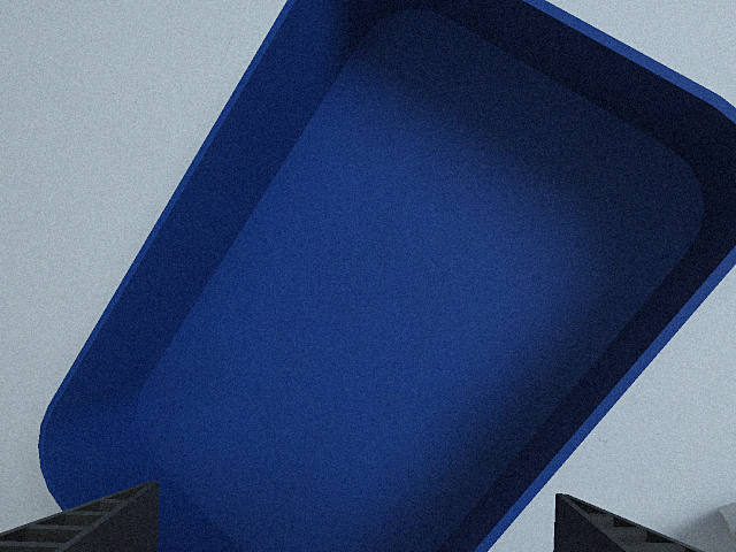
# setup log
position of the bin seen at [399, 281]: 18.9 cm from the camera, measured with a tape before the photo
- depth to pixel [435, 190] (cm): 18.5
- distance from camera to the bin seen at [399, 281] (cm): 18.9
